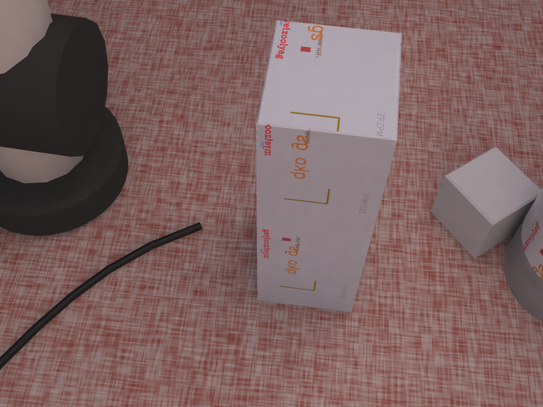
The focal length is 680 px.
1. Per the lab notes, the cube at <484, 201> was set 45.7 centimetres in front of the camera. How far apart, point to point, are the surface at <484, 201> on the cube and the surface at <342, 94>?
Roughly 18.1 centimetres.
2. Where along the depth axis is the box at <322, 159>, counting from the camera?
Roughly 32.6 centimetres.
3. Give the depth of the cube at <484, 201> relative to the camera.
45.7 centimetres.
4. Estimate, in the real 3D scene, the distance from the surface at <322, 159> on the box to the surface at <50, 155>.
Roughly 21.8 centimetres.
